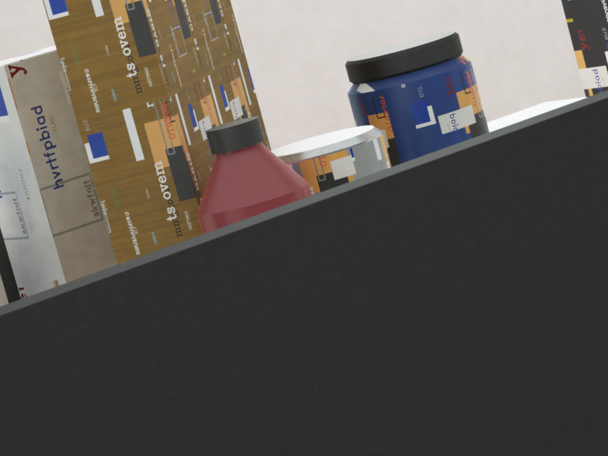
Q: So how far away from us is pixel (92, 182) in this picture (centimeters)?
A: 148.9 cm
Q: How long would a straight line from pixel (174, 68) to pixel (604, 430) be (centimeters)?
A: 48.3 cm
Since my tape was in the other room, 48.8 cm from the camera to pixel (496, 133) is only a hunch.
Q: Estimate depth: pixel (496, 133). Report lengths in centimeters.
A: 94.6 cm
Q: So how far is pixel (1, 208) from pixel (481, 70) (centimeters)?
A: 327.5 cm
